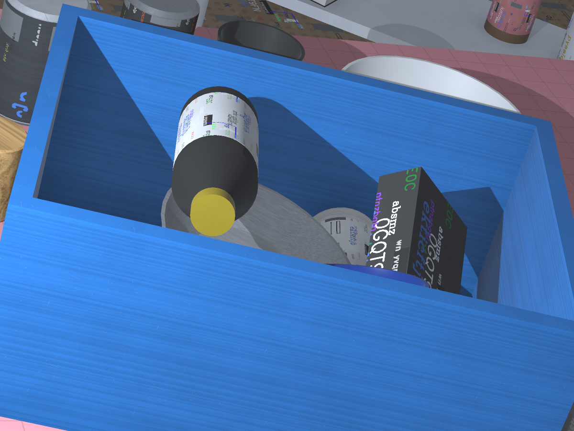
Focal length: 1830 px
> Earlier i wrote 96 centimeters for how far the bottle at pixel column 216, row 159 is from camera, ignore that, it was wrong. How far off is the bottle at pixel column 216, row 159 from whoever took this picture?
About 125 centimeters
